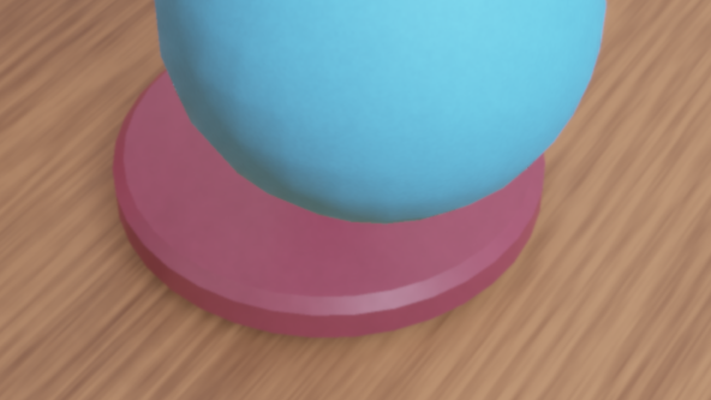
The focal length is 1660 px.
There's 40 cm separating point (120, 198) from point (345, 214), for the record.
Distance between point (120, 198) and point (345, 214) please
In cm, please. 40 cm, as you mentioned.
